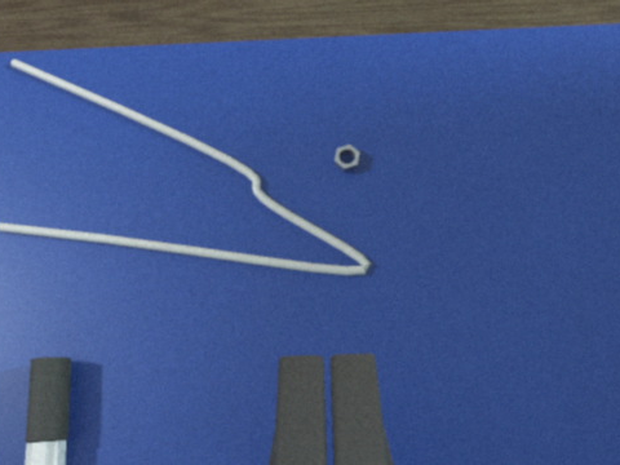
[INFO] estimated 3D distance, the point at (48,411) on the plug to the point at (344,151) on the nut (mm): 152
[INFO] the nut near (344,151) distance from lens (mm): 257
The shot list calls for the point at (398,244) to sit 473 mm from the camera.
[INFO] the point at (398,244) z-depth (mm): 247
